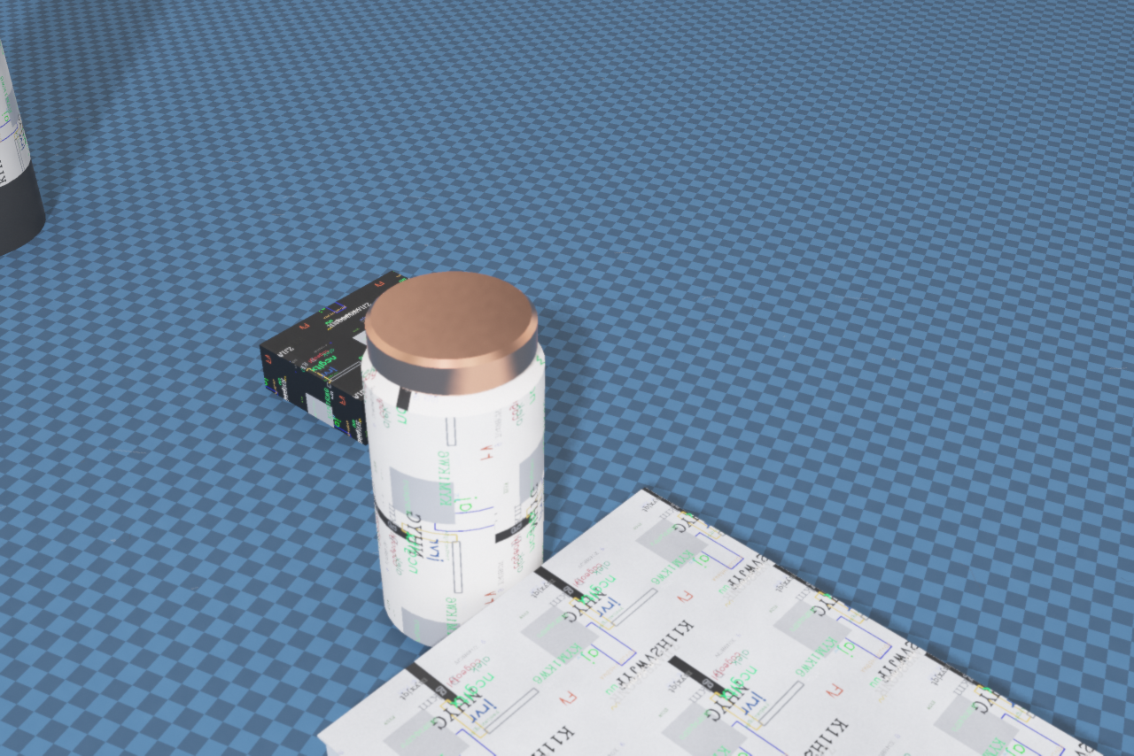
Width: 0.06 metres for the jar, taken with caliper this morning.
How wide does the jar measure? 0.06 metres
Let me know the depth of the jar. 0.412 metres
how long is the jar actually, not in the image 0.126 metres
